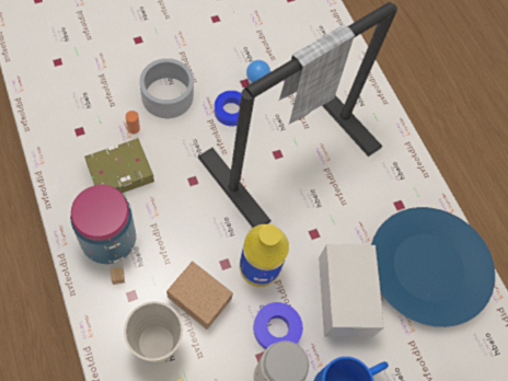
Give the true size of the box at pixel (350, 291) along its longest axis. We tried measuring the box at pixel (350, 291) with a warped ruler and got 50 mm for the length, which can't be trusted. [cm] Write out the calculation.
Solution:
Depth ≈ 93.3 cm
Opposite edges: (348, 245), (354, 336)
Span in the image = √((354 − 348)² + (336 − 245)²) = 91 px
Focal length ≈ 650 px
True span = depth × span in the image ÷ focal length = 93.3 × 91 ÷ 650 = 13.1 cm
